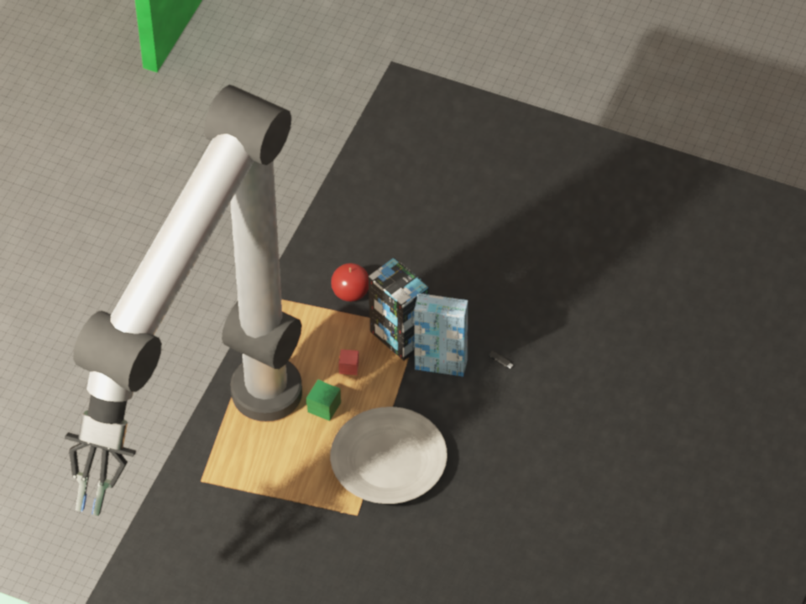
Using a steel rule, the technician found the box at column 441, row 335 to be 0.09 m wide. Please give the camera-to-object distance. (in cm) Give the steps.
Real size = 9.0 cm (from the question)
Edge pixels: (415, 335), (467, 335)
Size in pixels = 467 - 415 = 52 px
Focal length ≈ 3060 px
Distance from the camera = focal length × real size / size in pixels = 3060 × 9.0 / 52 = 529.6 cm
